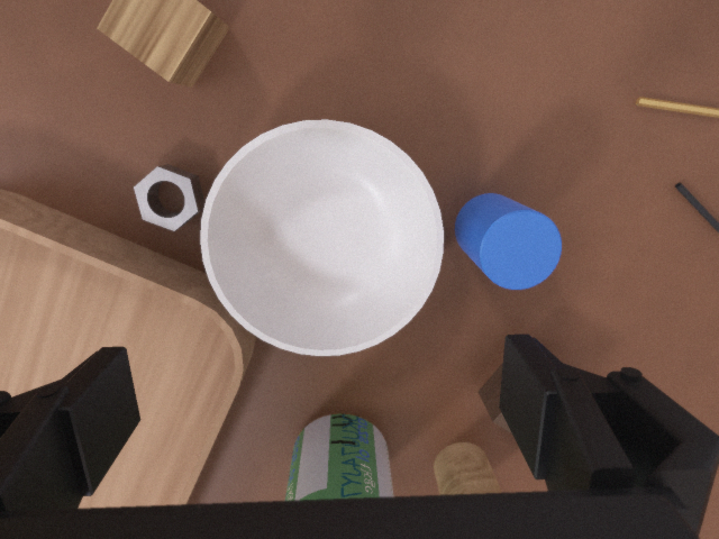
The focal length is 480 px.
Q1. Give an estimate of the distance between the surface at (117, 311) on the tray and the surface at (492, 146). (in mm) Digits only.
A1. 203

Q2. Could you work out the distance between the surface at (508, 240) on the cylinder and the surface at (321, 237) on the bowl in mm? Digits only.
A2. 89

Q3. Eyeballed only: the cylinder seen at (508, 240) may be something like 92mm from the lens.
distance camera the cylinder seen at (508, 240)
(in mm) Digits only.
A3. 193

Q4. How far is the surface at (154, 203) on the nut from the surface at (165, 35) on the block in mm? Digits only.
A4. 75

